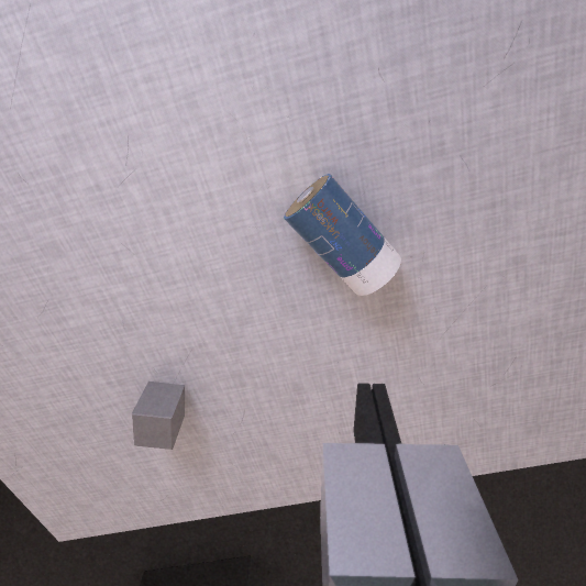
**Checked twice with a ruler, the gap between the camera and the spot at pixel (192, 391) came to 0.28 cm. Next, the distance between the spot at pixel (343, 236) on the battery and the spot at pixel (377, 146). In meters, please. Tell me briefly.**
Roughly 0.055 meters.

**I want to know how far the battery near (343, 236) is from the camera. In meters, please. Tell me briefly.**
Roughly 0.186 meters from the viewpoint.

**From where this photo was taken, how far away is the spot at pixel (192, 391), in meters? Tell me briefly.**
Roughly 0.277 meters. The 0.28 cm figure must have the wrong number or unit.

